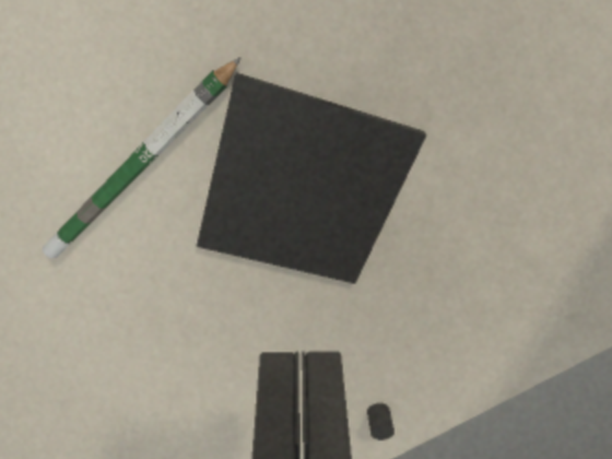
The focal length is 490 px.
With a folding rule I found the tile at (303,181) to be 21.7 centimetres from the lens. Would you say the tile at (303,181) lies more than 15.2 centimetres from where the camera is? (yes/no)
yes

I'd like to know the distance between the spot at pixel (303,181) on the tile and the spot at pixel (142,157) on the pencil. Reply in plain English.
I get 6.9 centimetres.

